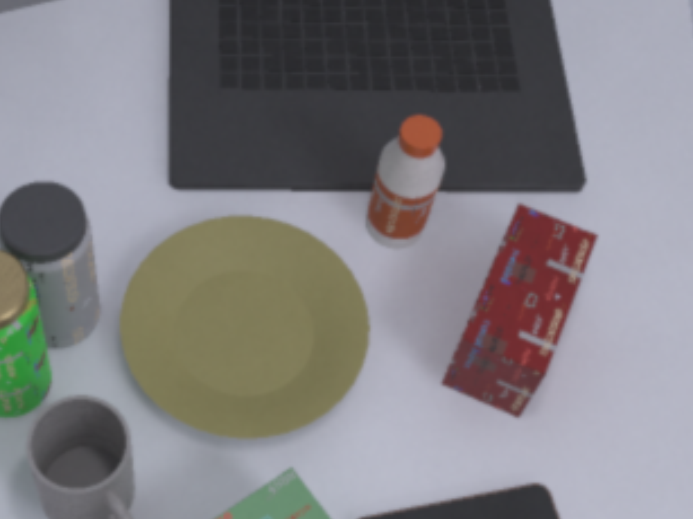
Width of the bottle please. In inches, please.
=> 1.7 in
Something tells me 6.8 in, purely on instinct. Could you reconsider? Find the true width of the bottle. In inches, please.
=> 1.7 in
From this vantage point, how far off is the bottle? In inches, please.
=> 36.2 in
